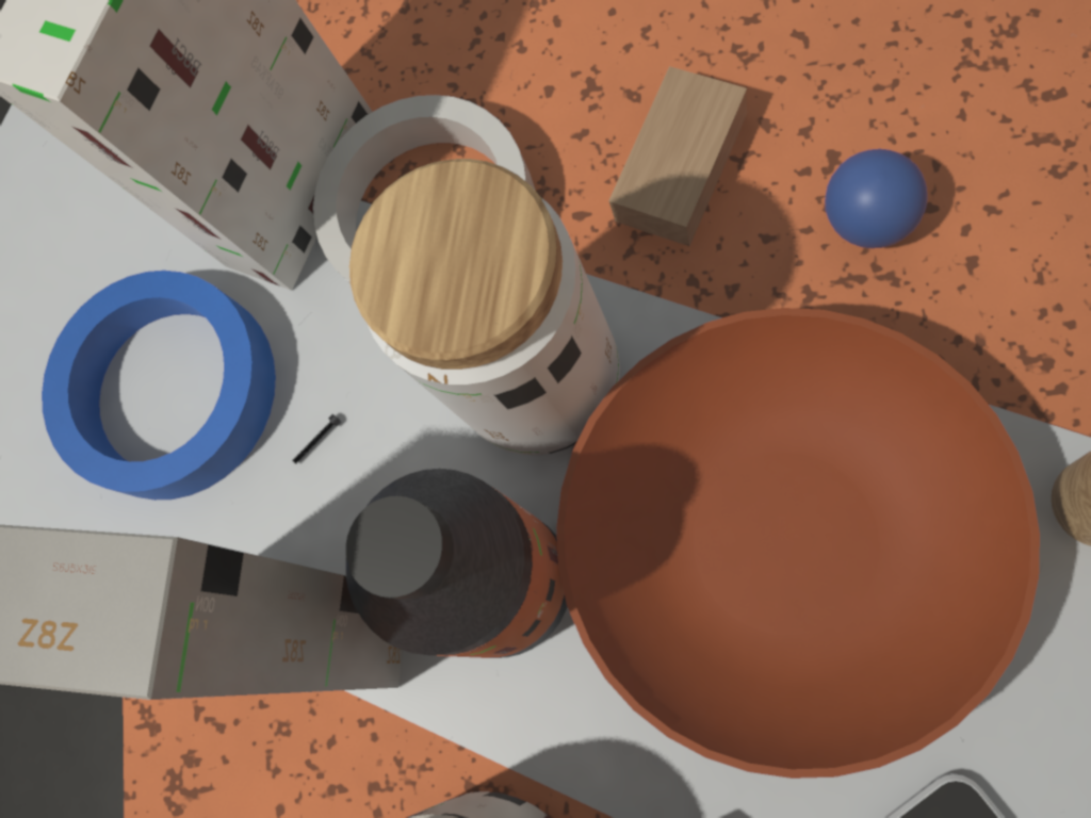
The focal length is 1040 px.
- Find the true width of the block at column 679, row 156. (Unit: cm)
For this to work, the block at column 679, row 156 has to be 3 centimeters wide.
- 3.9 cm
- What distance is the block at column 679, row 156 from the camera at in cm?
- 44.5 cm
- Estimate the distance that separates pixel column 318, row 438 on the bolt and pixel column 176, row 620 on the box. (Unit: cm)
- 20.2 cm
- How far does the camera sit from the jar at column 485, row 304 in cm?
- 31.4 cm
